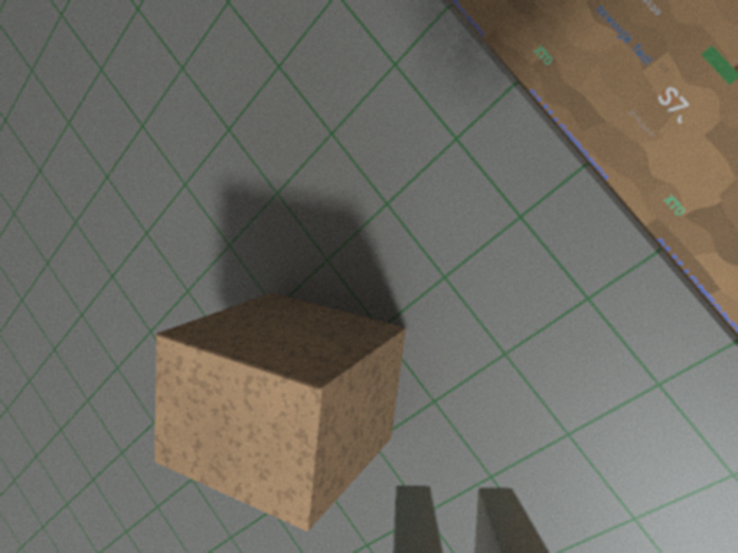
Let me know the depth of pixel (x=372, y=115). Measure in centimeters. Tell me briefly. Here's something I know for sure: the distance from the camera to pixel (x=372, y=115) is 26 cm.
Depth: 26 cm.
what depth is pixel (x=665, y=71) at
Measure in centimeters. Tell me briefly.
The depth is 95 cm.
